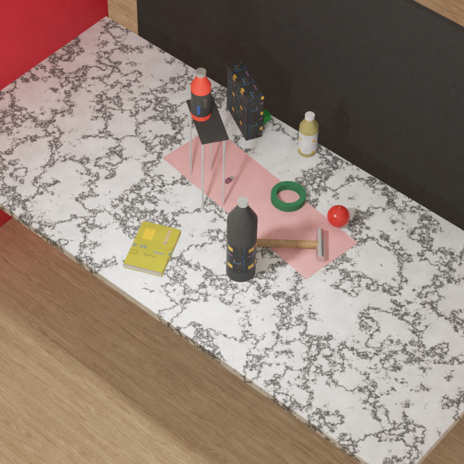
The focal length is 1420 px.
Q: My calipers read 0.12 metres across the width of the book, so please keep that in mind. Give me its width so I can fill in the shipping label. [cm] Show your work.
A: True span: about 12.0 cm (from the question)
So the width is 12.0 cm.
